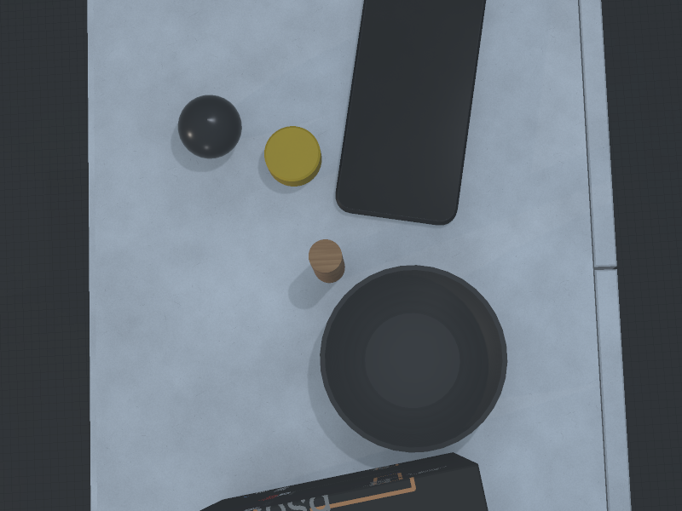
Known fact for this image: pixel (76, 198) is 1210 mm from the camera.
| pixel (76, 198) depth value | 1210 mm. |
